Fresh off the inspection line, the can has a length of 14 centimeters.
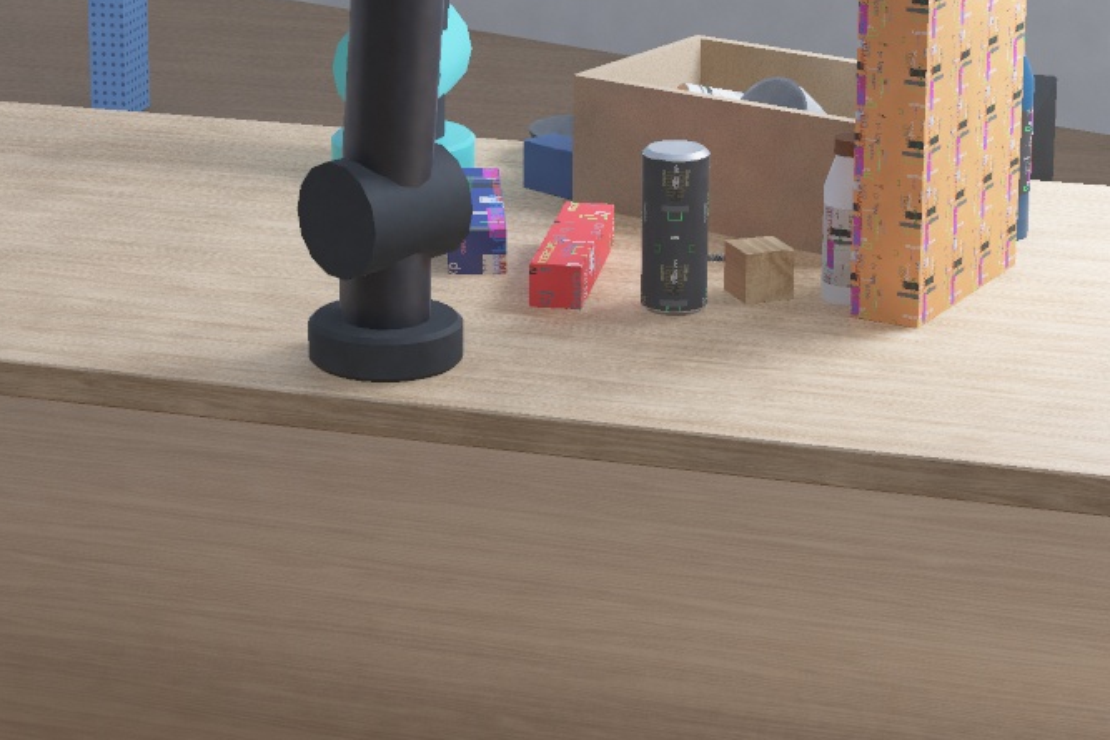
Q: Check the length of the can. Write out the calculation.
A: True size ~ 14.0 cm (given)
So the length is 14.0 cm.
